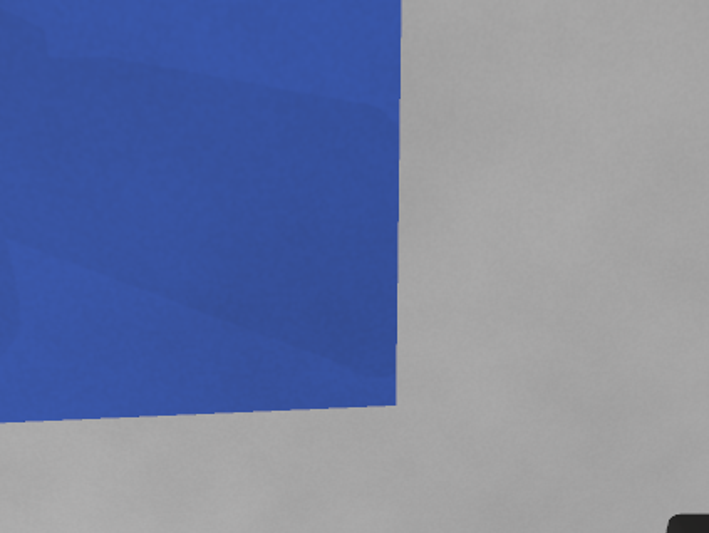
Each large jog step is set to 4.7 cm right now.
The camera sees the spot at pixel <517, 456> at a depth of 17.1 cm.
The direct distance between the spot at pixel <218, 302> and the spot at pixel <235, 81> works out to 2.5 cm.
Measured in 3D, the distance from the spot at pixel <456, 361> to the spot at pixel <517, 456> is 2.7 cm.
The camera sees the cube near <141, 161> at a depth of 8.9 cm.
